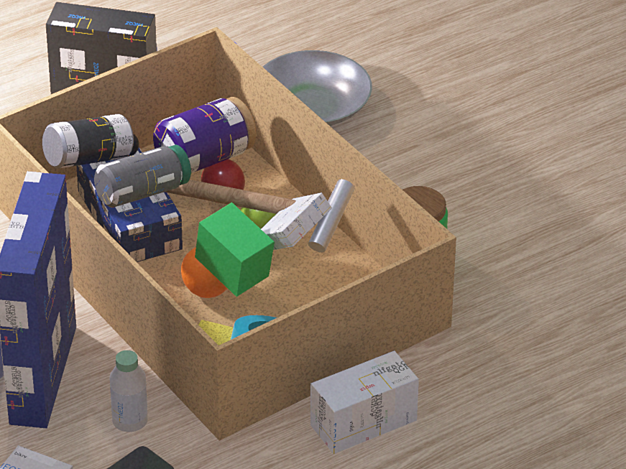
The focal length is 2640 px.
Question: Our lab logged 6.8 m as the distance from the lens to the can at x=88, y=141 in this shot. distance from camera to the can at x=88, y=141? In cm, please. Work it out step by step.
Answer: Distance from the camera = 680.0 cm (from the question)
So the depth is 680.0 cm.
